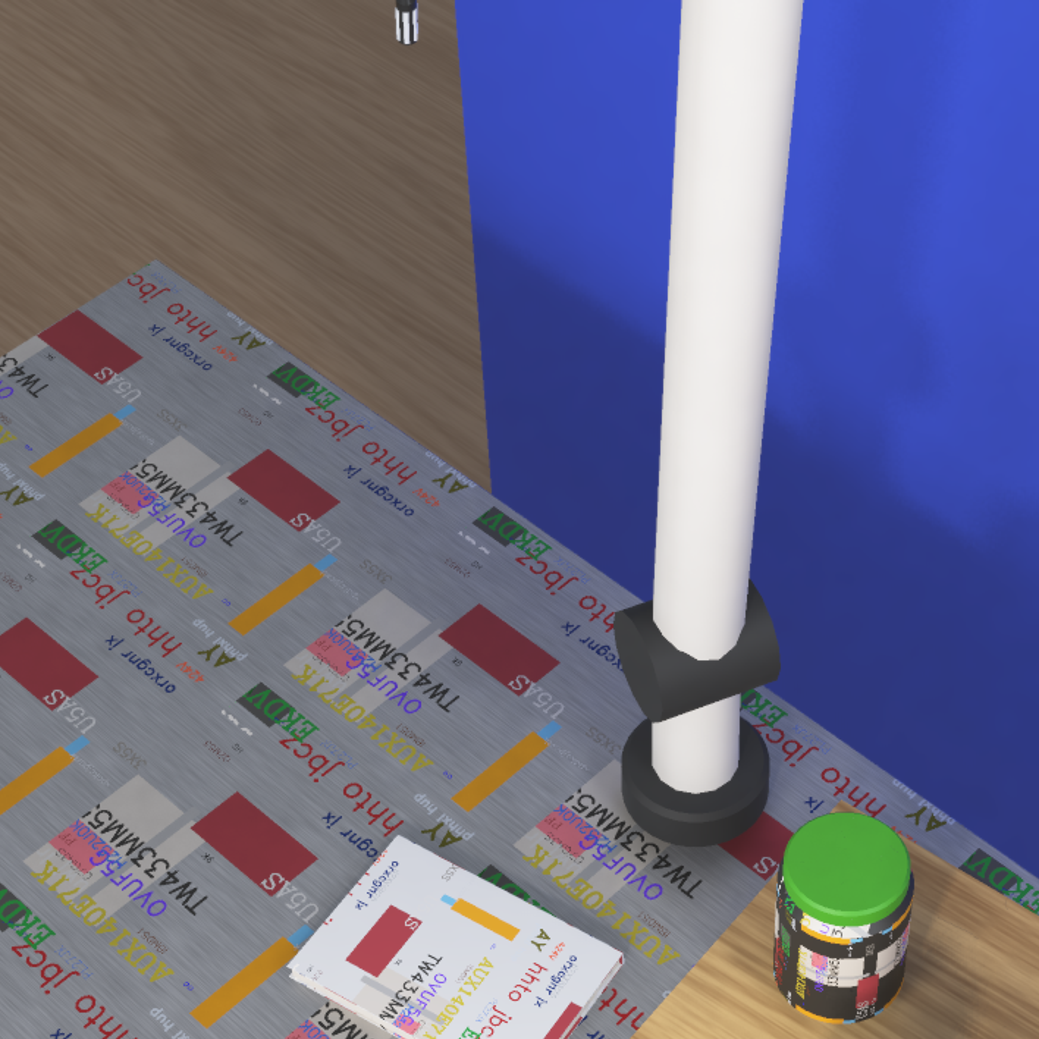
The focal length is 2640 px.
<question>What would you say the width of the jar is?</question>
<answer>Just about 8 centimeters.</answer>
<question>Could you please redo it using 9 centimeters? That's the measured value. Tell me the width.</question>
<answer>9 centimeters, going by the figure you gave.</answer>
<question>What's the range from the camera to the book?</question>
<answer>The depth is 187 centimeters.</answer>
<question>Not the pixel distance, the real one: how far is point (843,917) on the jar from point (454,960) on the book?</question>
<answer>30 centimeters</answer>
